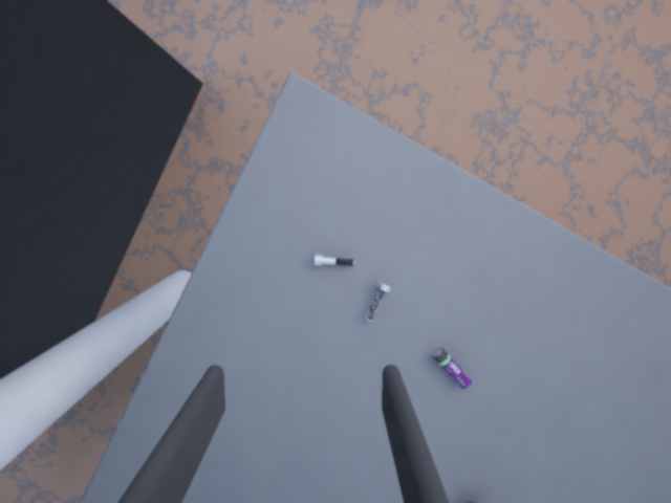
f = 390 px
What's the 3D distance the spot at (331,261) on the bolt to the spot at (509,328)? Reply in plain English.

~20.6 cm

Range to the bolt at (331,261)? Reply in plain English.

The camera is 38.7 cm from the bolt at (331,261).

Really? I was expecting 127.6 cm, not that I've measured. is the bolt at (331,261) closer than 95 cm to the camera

yes

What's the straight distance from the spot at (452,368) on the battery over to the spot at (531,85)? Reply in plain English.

Roughly 99.8 cm.

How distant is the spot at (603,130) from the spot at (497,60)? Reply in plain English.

Roughly 37.4 cm.

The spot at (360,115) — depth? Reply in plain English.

The depth is 37.4 cm.

